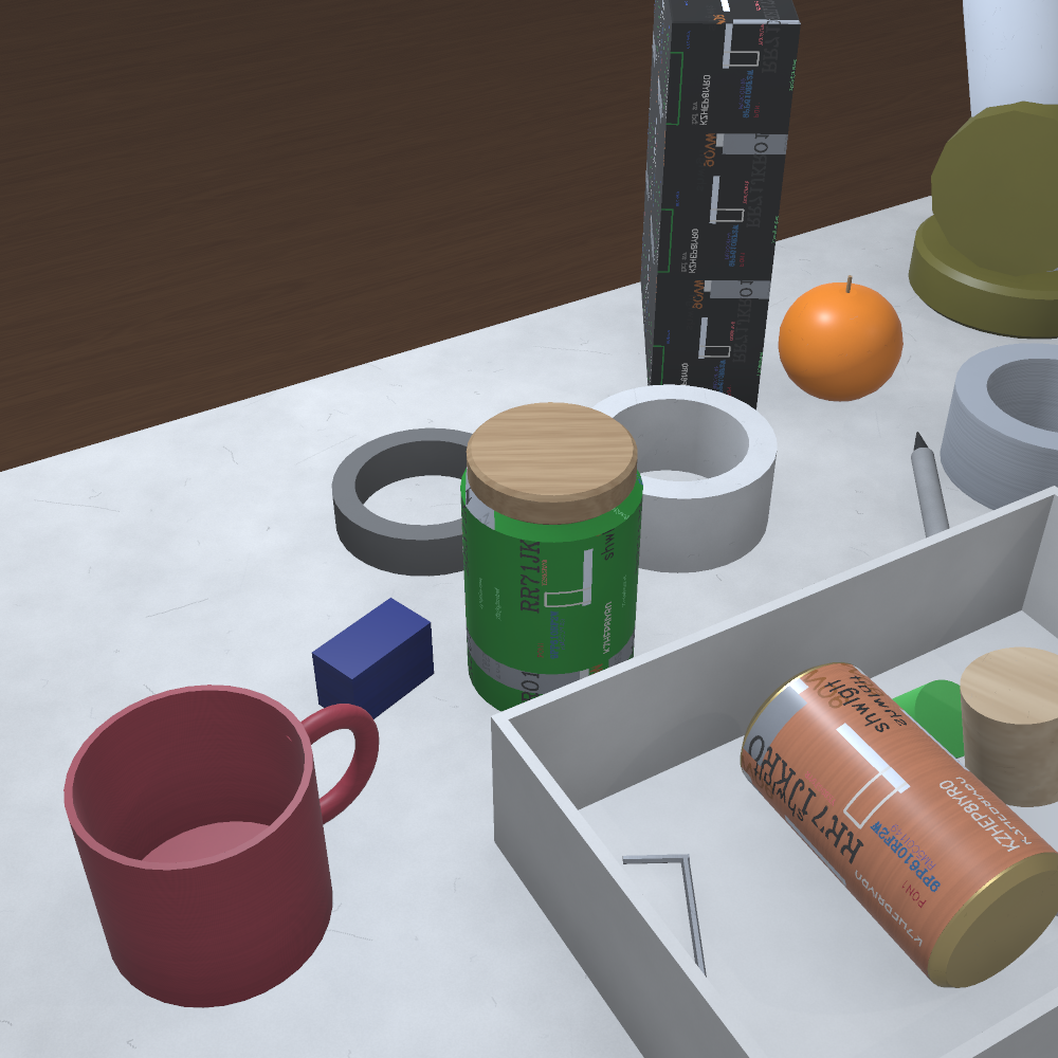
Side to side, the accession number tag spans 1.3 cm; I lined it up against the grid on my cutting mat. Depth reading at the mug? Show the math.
True span ≈ 9.8 cm
Endpoints: (71, 825), (328, 864)
Apparent span = √((328 - 71)² + (864 - 825)²) = 260 px
Focal length ≈ 1410 px
Depth = focal length · true span / apparent span = 1410 · 9.8 / 260 = 53.1 cm
